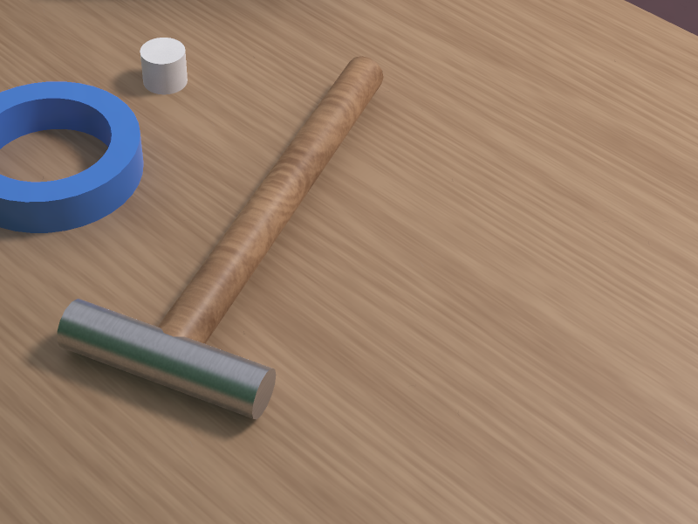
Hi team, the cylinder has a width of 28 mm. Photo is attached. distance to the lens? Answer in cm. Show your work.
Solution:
Real span ≈ 2.8 cm, as given
Edge pixels: (141, 67), (185, 64)
Span in pixels = √((185 − 141)² + (67 − 64)²) = 44 px
Focal length ≈ 1220 px
Depth = focal length × real span / span in pixels = 1220 × 2.8 / 44 = 77.6 cm
